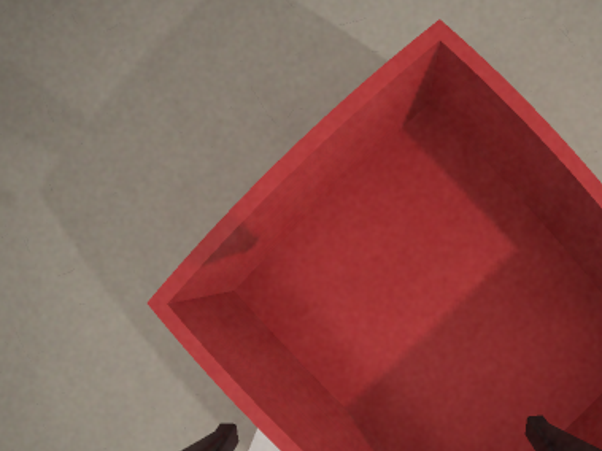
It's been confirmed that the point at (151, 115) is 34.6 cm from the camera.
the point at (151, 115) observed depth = 34.6 cm
